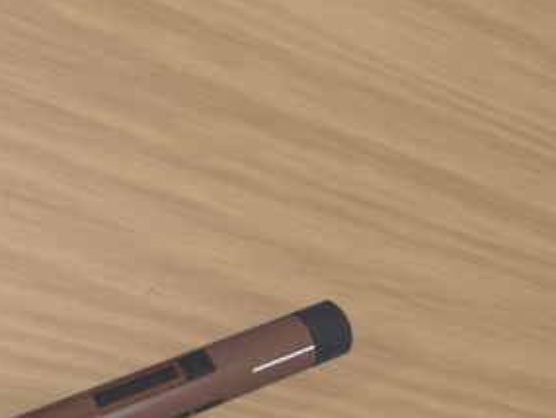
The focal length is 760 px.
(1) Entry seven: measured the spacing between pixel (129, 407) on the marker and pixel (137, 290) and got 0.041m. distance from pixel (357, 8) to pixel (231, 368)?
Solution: 0.141m
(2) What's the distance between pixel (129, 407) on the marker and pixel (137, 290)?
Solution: 0.041m
